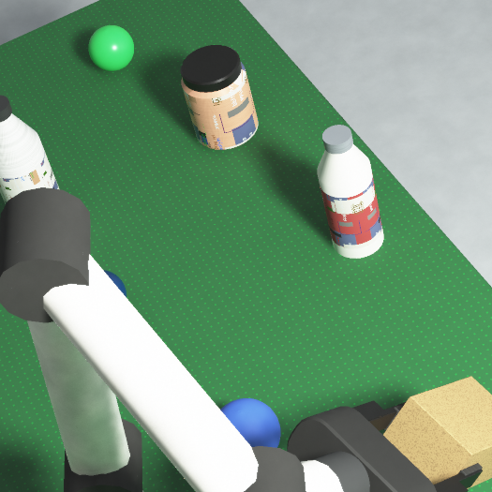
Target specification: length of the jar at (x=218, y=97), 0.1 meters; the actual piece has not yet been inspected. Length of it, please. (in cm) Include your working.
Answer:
Distance from the camera ≈ 186.5 cm
Edge pixels: (205, 46), (231, 148)
Size in pixels = √((231 - 205)² + (148 - 46)²) = 105 px
Focal length ≈ 1620 px
Physical size = distance from the camera × size in pixels / focal length = 186.5 × 105 / 1620 = 12.1 cm
